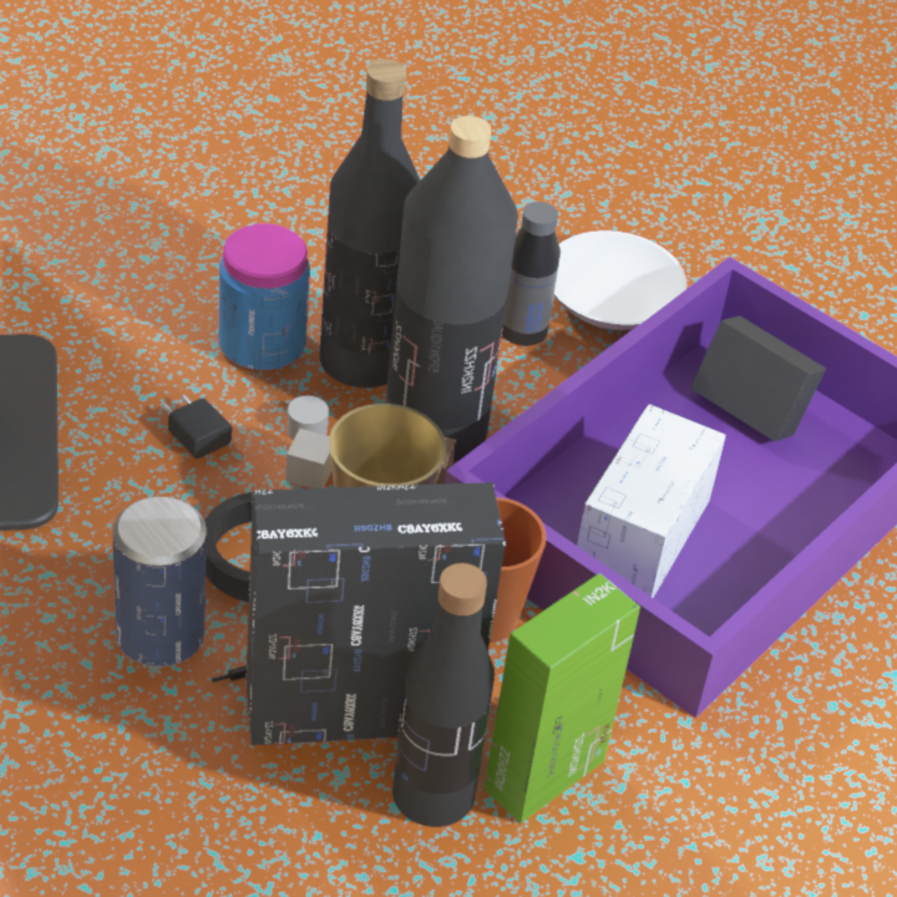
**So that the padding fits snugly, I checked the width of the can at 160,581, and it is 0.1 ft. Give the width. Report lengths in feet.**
0.1

